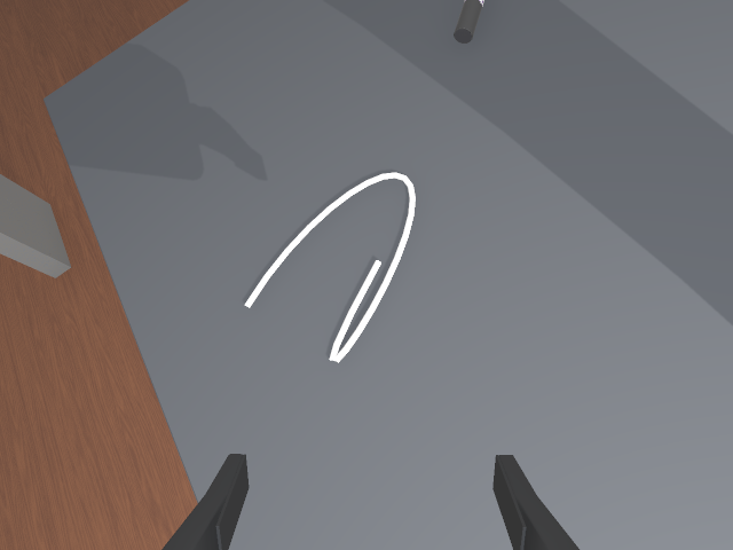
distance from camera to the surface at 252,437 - 37.1 cm
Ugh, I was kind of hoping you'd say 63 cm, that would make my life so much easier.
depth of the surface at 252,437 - 37.1 cm
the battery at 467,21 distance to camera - 45.2 cm
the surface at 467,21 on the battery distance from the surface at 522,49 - 5.8 cm
